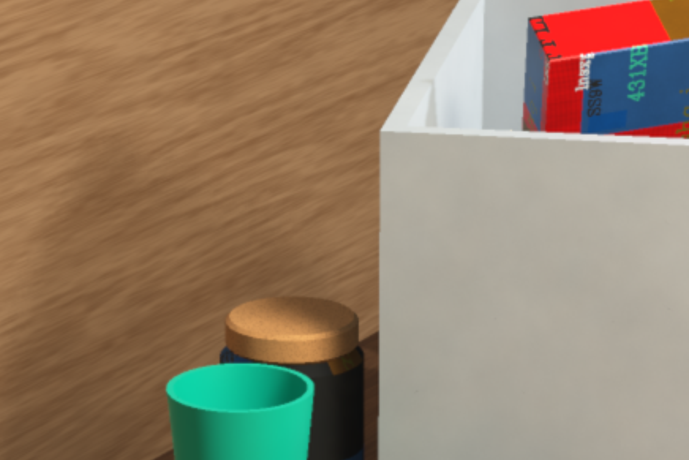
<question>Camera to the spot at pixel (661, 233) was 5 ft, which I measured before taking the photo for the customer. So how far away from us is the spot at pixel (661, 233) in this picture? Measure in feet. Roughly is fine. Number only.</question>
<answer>5</answer>
